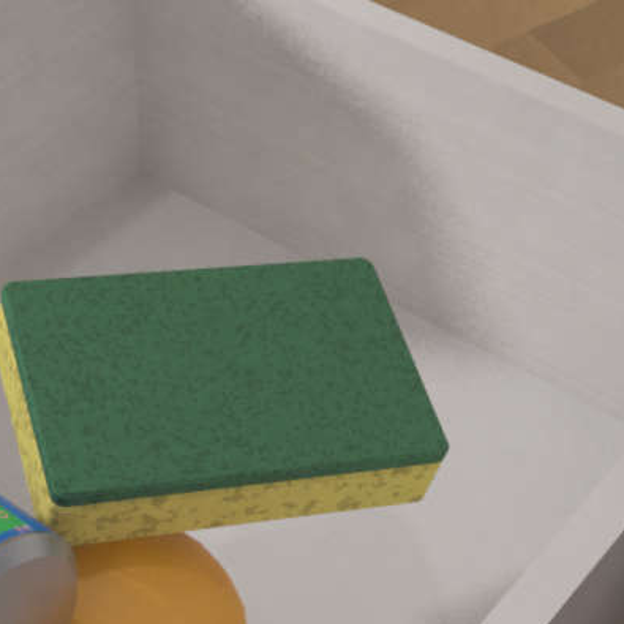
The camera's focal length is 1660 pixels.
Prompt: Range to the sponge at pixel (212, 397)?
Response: roughly 45.6 centimetres

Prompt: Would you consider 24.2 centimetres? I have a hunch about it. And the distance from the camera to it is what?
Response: roughly 45.6 centimetres

